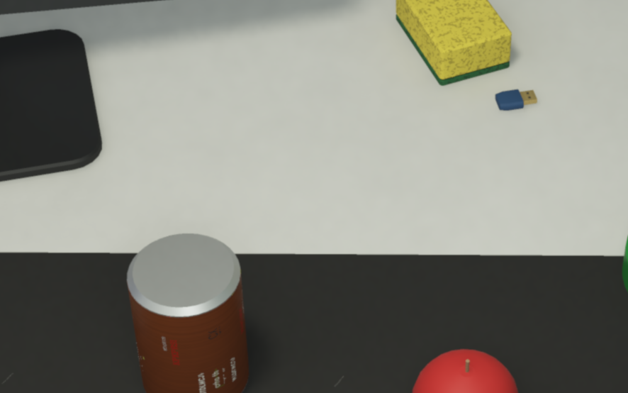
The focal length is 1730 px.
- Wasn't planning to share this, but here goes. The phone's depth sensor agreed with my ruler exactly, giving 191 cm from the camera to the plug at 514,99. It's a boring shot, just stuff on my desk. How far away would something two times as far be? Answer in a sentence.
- It works out to 382 cm.
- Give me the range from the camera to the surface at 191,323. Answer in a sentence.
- It's 152.1 cm away.
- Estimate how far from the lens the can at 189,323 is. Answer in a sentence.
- It's 152 cm away.
